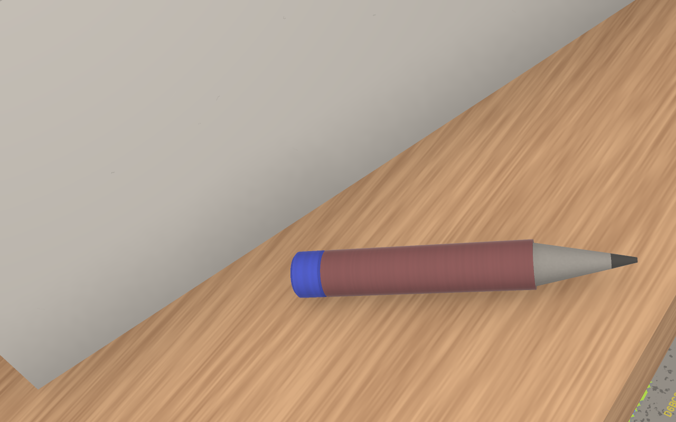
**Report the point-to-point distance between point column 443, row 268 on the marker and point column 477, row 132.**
3 in

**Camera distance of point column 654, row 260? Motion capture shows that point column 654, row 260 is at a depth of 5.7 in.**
5.7 in

